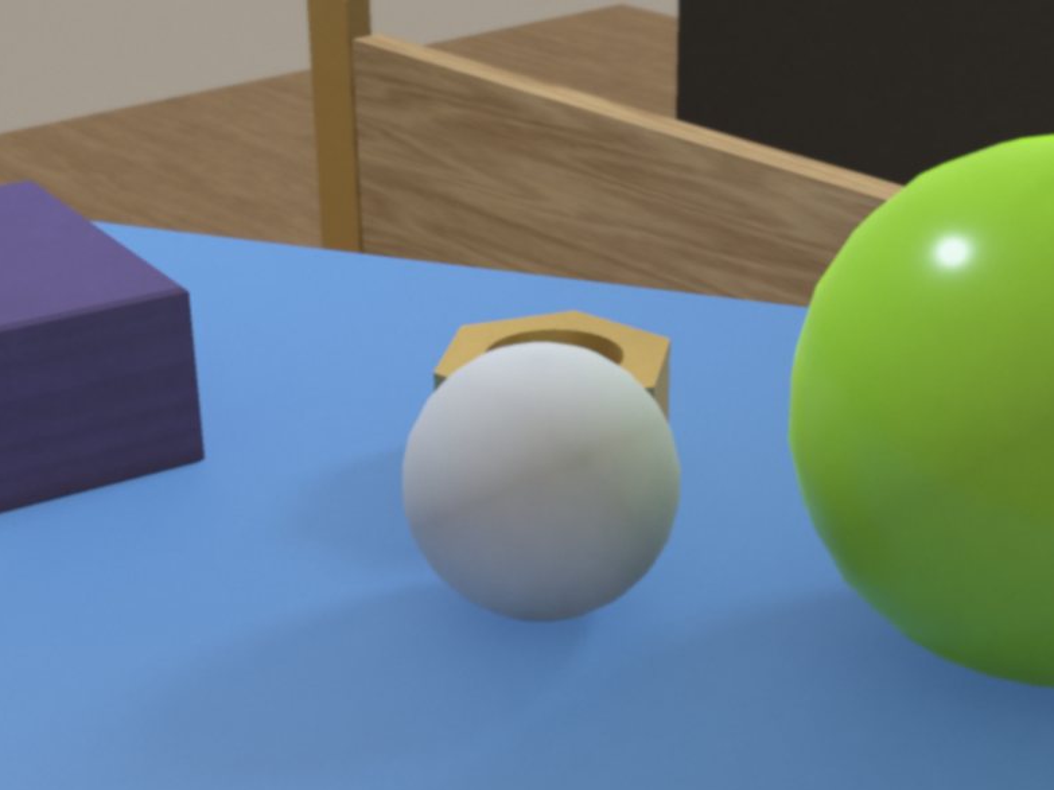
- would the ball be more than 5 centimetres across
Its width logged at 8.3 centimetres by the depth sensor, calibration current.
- yes
